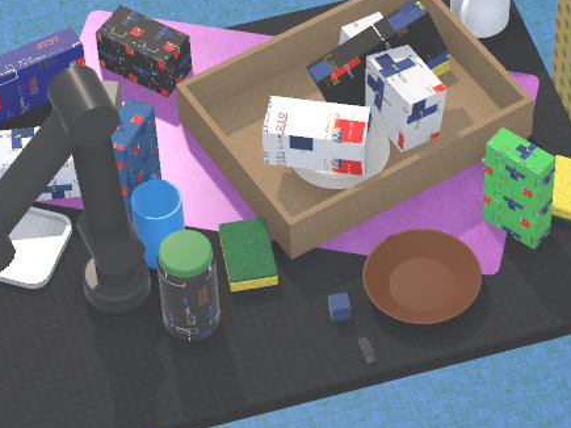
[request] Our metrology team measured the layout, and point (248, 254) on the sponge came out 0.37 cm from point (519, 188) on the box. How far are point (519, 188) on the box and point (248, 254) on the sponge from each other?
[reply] About 0.37 m, going by the photo. Is 0.37 cm a typo?
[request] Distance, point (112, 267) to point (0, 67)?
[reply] 0.4 m
